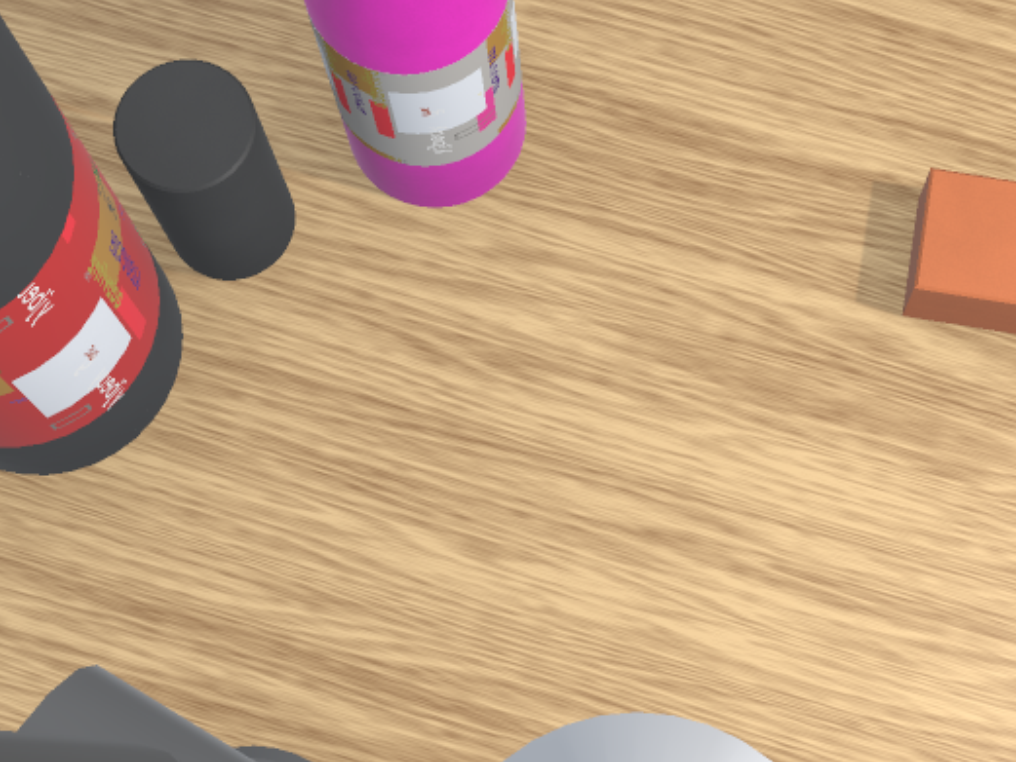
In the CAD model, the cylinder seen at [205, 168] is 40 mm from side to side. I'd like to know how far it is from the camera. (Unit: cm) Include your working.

Actual size ≈ 4.0 cm (as stated)
Endpoints: (146, 200), (266, 140)
Size in the image = sqrt((266 - 146)^2 + (200 - 140)^2) = 134 px
Focal length ≈ 2270 px
Depth = focal length * actual size / size in the image = 2270 * 4.0 / 134 = 67.8 cm
